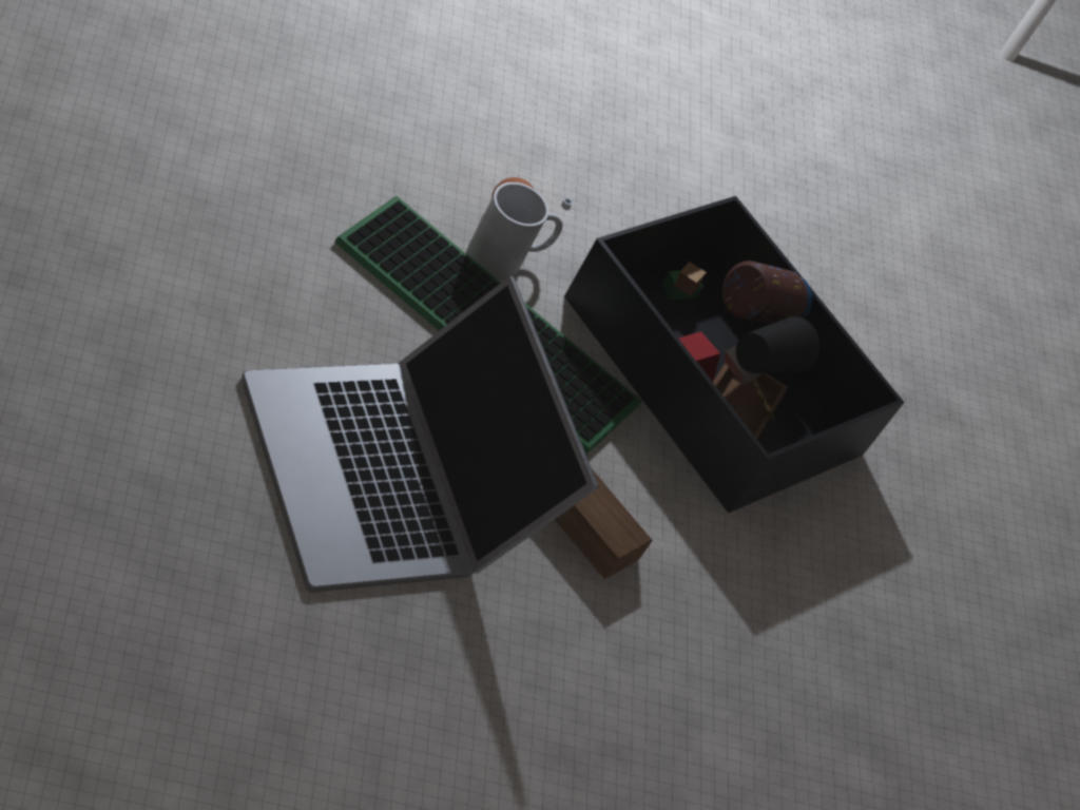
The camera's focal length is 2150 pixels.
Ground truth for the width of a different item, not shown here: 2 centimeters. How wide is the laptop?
about 35 centimeters
